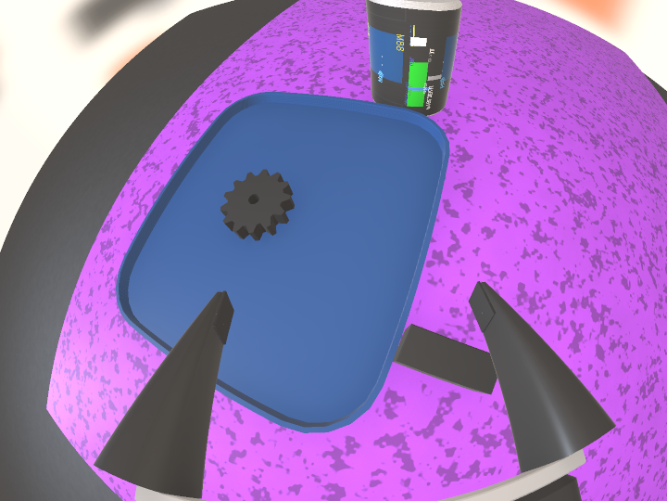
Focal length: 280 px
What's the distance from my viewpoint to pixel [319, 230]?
about 18.4 centimetres
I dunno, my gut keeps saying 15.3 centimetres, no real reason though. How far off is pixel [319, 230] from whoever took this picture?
about 18.4 centimetres
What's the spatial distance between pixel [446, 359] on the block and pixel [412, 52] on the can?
about 20.1 centimetres
